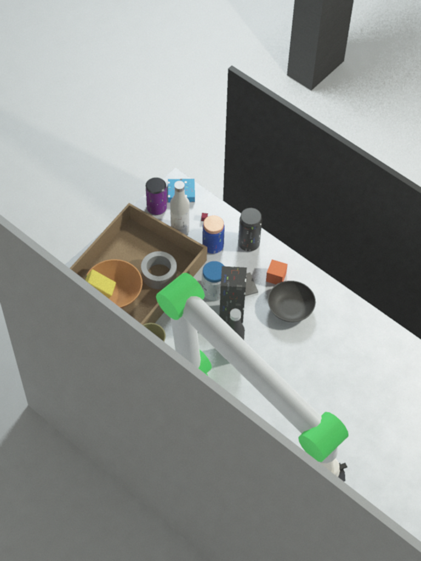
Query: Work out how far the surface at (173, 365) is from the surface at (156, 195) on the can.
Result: Roughly 3.1 feet in a straight line.
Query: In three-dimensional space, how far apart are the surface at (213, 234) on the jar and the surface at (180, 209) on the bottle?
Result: Around 0.4 feet, point to point.
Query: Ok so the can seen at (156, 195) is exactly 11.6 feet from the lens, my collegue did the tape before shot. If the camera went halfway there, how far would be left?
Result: Going by the figure you gave, it's 5.8 feet.
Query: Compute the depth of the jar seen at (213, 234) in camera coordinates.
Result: 11.3 feet from the camera.
